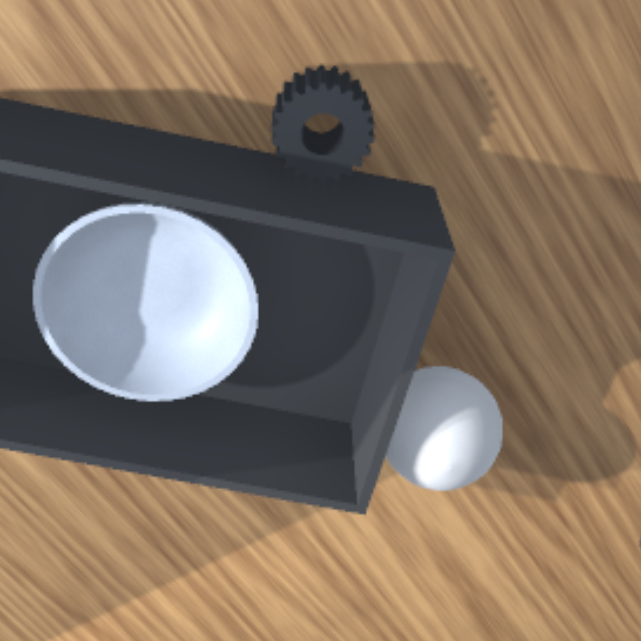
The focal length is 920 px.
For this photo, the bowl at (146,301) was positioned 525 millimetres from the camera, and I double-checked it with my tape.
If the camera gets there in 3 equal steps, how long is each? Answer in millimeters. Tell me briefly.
That would be 175 millimetres.
